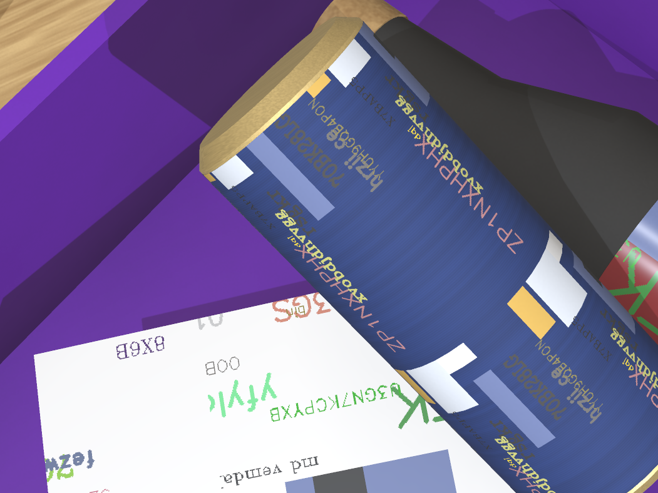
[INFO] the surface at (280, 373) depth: 0.36 meters
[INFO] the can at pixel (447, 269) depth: 0.28 meters
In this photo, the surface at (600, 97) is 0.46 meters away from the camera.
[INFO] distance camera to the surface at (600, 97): 0.46 meters
